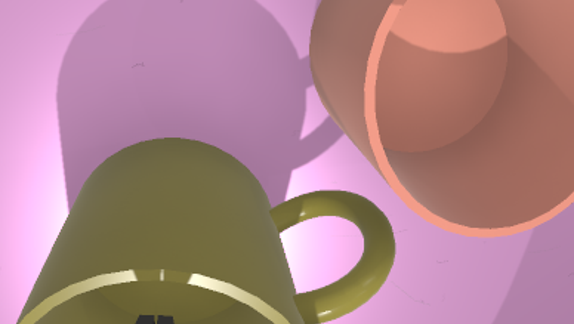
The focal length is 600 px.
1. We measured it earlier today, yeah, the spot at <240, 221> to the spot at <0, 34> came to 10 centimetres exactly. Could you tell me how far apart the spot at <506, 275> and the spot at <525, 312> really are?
2.3 centimetres
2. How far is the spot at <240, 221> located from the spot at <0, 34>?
10 centimetres
